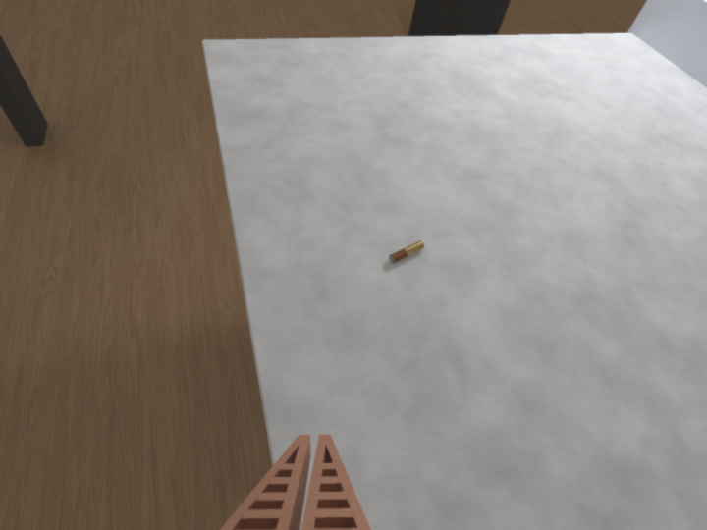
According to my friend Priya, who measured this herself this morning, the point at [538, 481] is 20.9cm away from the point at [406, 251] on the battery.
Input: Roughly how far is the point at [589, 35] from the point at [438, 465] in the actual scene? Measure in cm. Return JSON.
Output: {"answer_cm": 84.1}
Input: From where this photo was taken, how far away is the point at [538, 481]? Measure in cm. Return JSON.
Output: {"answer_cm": 29.1}
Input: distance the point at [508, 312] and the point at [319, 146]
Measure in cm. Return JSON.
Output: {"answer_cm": 27.8}
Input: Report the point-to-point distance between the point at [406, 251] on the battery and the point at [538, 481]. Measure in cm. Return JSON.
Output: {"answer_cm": 20.9}
